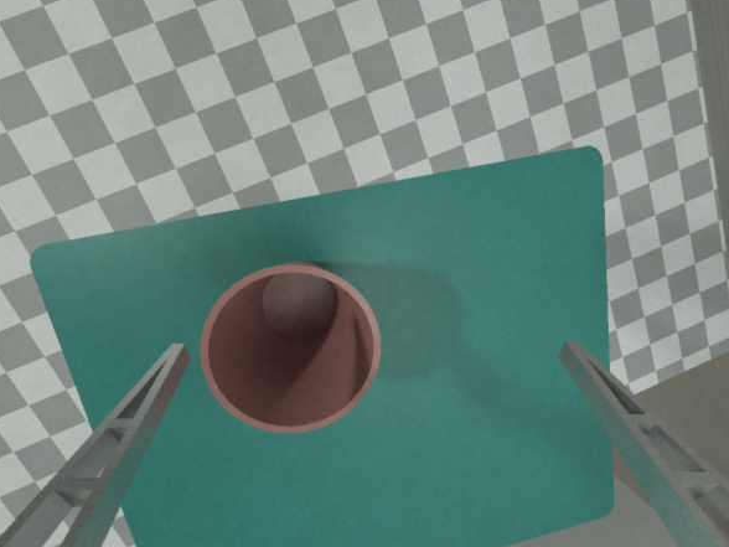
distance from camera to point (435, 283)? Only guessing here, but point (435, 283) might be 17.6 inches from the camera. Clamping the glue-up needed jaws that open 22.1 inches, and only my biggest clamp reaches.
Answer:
Estimated at 8.9 inches.
